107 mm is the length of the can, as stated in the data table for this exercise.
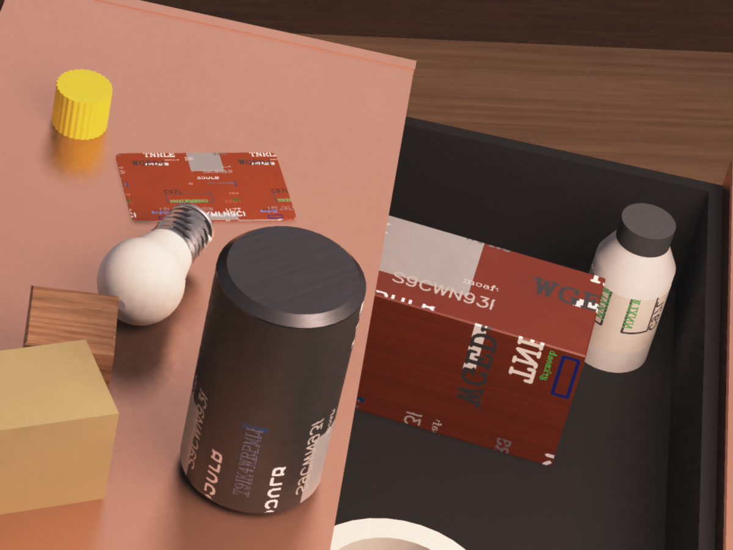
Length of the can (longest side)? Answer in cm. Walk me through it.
Actual size: about 10.7 cm (given)
There's nothing to calculate: the length is 10.7 cm.
